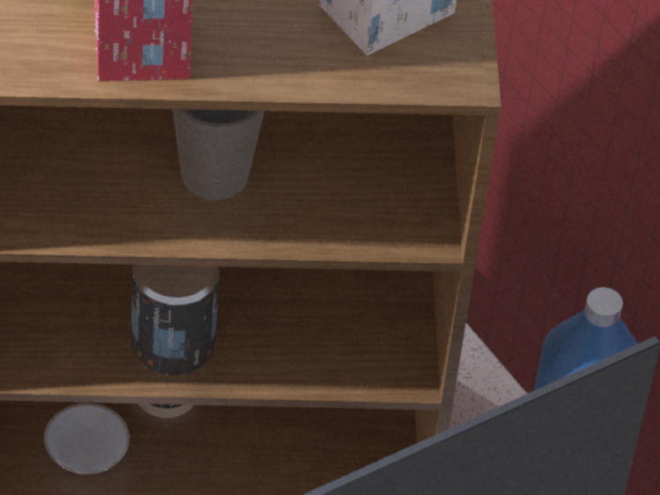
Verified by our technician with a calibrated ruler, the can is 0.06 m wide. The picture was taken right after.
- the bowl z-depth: 2.33 m.
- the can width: 0.06 m.
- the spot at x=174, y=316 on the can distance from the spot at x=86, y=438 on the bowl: 0.25 m.
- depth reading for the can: 2.12 m.
